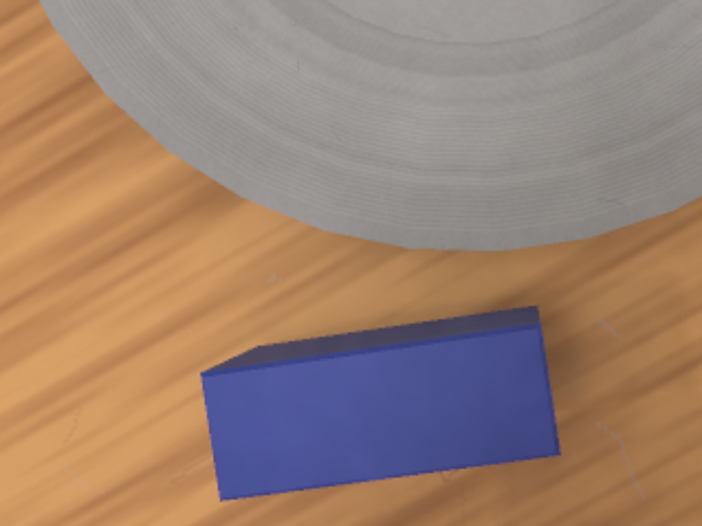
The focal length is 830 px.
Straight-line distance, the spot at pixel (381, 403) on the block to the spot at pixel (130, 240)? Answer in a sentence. In the real scene, the spot at pixel (381, 403) on the block and the spot at pixel (130, 240) are separated by 6.7 centimetres, point to point.
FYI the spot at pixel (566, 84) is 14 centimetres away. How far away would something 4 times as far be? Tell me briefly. It works out to 56 centimetres.
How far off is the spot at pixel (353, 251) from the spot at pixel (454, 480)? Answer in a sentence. Measured point to point, the spot at pixel (454, 480) and the spot at pixel (353, 251) are 4.7 centimetres apart.
